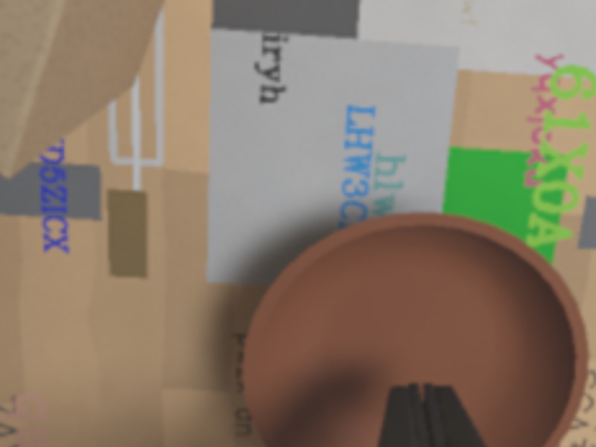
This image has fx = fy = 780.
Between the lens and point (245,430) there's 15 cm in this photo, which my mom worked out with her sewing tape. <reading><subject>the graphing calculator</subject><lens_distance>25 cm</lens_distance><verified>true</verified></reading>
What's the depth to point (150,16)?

Point (150,16) sits 12 cm from the camera.

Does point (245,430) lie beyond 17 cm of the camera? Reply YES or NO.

NO

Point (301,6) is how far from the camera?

The camera sees point (301,6) at a depth of 12 cm.

